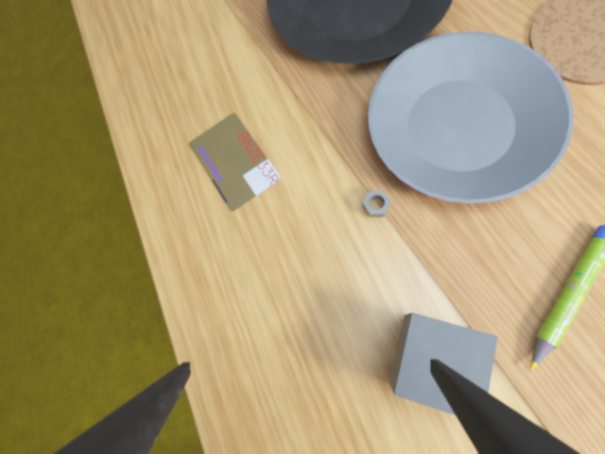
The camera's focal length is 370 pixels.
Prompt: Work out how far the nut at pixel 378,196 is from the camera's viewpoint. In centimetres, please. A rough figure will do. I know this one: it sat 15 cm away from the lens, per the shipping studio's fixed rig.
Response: 15

